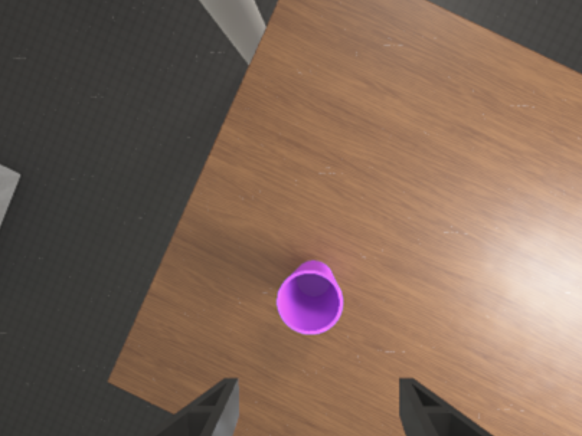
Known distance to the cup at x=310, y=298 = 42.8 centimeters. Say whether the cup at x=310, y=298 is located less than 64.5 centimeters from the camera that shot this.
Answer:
yes
